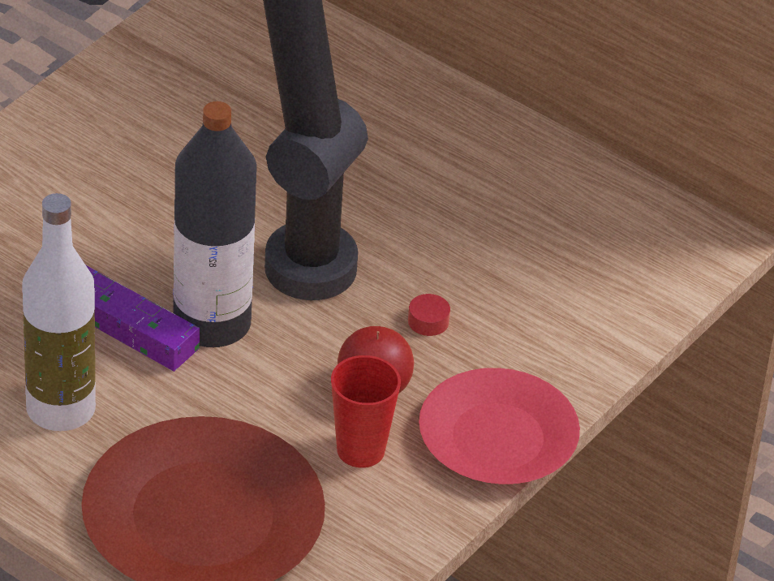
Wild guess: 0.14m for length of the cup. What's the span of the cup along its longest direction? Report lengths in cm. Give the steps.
Depth ≈ 354.6 cm
Opposite edges: (365, 355), (365, 466)
Apparent size = 466 − 355 = 111 px
Focal length ≈ 3310 px
True size = depth × apparent size ÷ focal length = 354.6 × 111 ÷ 3310 = 11.9 cm
